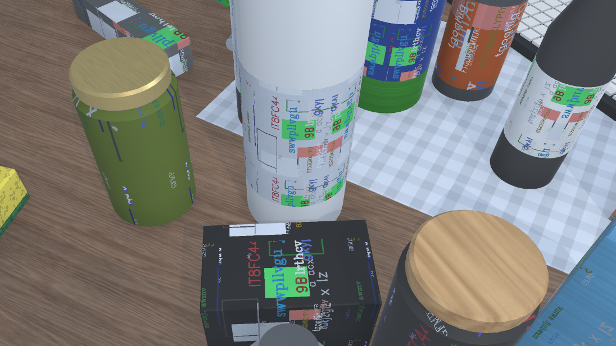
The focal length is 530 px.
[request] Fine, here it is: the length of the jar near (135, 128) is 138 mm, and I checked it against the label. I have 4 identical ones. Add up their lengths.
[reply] 552 mm
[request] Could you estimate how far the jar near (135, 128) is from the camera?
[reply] 342 mm
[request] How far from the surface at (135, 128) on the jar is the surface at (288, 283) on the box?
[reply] 140 mm
